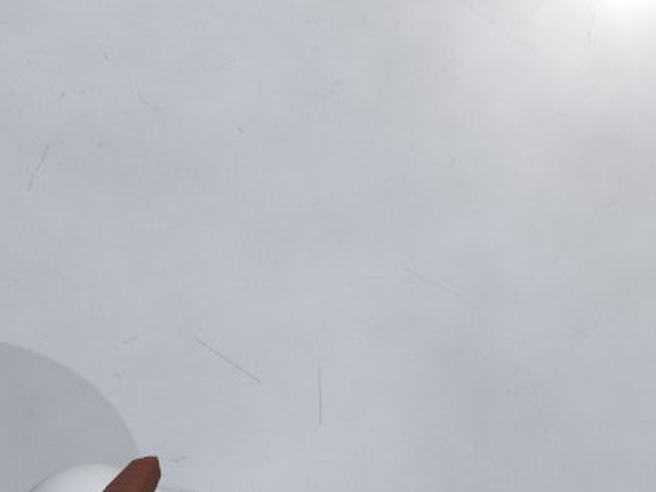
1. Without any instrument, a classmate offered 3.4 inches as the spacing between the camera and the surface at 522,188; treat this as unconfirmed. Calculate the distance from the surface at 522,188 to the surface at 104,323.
5.2 inches.
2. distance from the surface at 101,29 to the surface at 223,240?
3 inches.
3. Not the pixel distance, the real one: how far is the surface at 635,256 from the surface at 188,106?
5.8 inches.
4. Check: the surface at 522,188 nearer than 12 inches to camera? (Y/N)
Y.
